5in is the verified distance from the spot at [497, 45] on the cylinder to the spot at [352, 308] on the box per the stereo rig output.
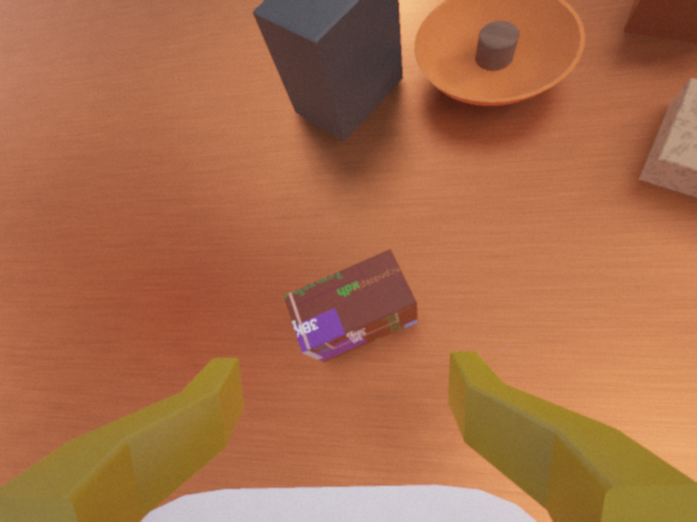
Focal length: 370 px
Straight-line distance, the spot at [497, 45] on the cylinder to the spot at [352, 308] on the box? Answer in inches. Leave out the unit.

5

